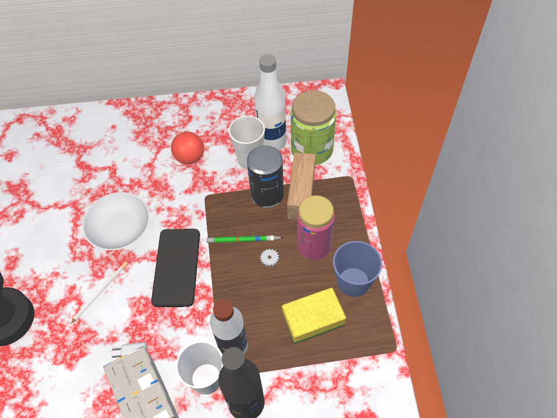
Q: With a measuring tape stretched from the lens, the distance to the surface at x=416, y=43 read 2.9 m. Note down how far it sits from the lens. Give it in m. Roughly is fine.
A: 2.9 m
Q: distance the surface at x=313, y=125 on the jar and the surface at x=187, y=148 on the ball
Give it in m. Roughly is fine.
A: 0.28 m
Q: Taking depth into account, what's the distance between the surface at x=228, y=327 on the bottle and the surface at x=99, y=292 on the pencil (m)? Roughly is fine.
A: 0.32 m
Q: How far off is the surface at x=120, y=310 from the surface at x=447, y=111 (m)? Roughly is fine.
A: 2 m
